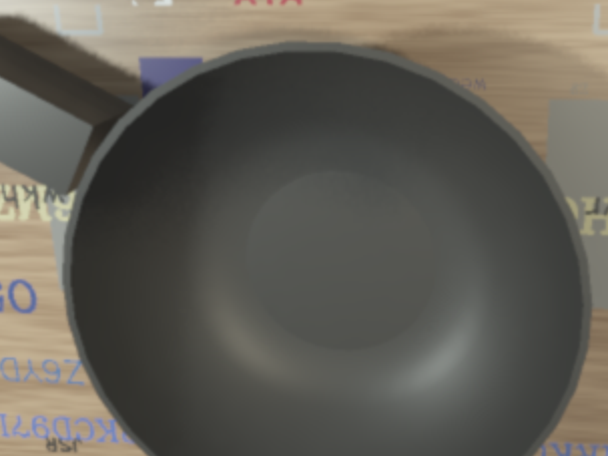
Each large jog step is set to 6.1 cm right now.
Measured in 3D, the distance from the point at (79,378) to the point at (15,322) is 3.8 cm.
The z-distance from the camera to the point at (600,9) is 28.8 cm.
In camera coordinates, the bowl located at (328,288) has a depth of 34.2 cm.
